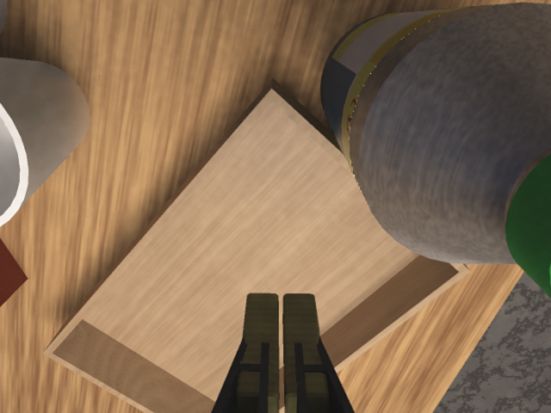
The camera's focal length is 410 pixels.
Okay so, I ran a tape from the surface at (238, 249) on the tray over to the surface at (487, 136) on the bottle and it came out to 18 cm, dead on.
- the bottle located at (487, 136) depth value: 7.5 cm
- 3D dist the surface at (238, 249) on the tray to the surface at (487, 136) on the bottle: 18 cm
